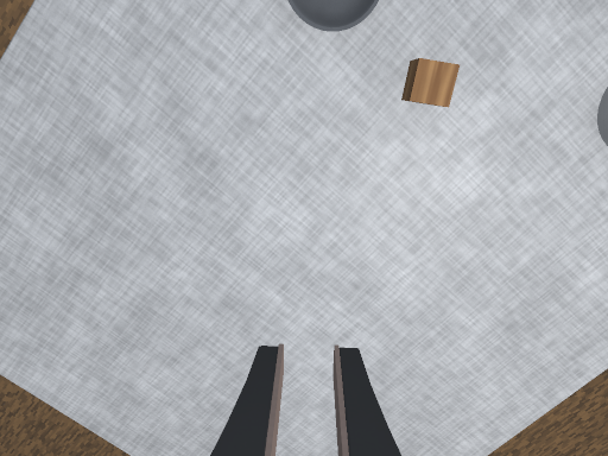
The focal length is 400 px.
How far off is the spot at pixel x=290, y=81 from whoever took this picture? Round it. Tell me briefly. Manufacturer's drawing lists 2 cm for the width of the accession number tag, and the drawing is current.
Close to 37 cm.
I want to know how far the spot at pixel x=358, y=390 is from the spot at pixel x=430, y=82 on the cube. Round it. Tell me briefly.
It comes to 30 cm.
